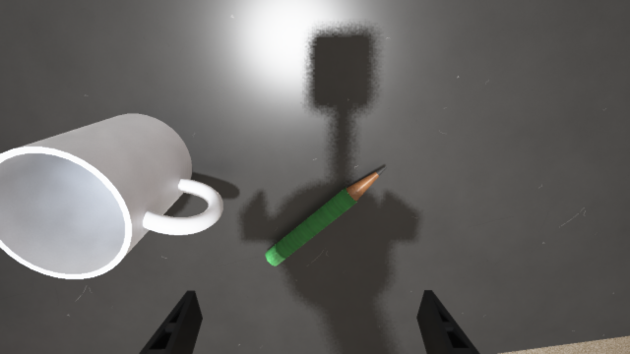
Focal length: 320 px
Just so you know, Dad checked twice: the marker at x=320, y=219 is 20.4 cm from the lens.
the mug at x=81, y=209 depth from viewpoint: 17.9 cm.
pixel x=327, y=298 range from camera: 24 cm.
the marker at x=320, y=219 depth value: 20.4 cm.
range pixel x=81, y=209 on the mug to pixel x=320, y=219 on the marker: 13.5 cm.
